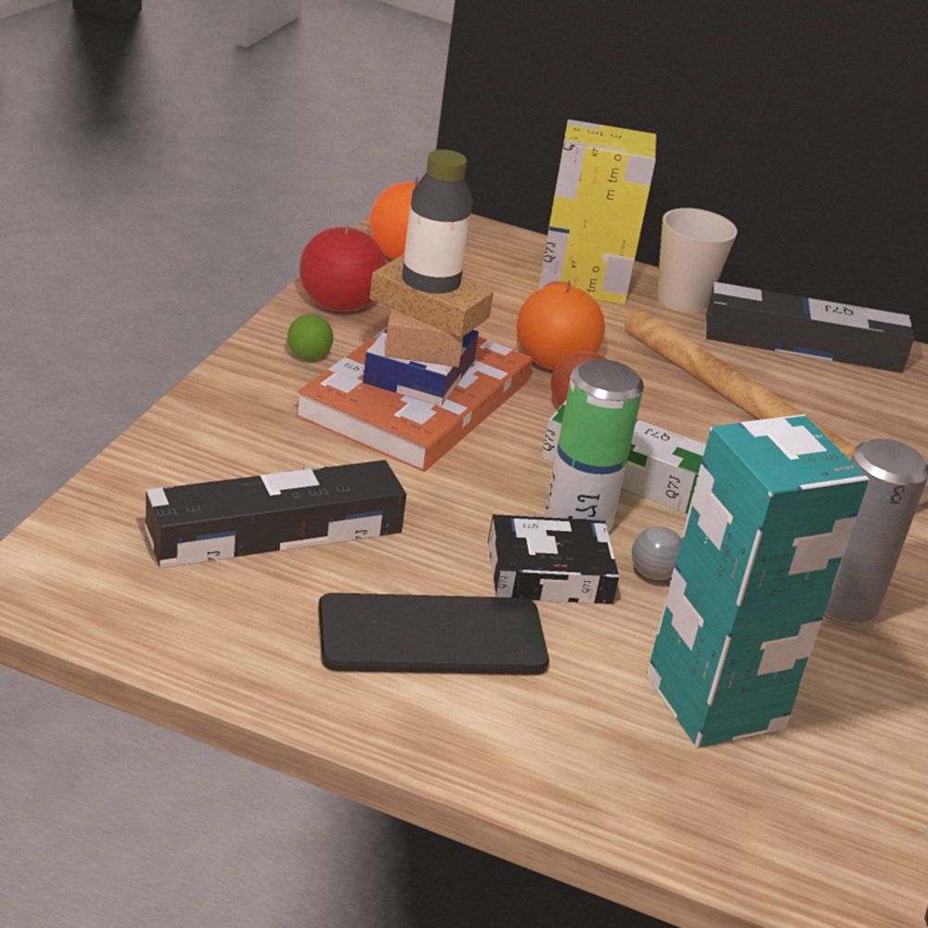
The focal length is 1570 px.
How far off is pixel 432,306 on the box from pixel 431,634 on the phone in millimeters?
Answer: 303 mm
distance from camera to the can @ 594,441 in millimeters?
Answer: 1132 mm
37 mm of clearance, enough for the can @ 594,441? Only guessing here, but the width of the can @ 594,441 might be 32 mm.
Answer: no
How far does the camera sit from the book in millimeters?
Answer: 1255 mm
